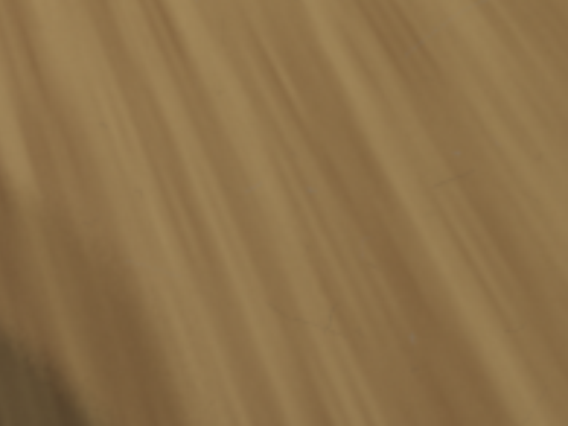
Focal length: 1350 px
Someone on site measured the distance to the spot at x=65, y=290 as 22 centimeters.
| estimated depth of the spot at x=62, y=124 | 24.3 centimeters. |
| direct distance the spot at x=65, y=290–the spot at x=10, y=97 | 4.7 centimeters. |
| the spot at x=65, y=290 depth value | 22 centimeters. |
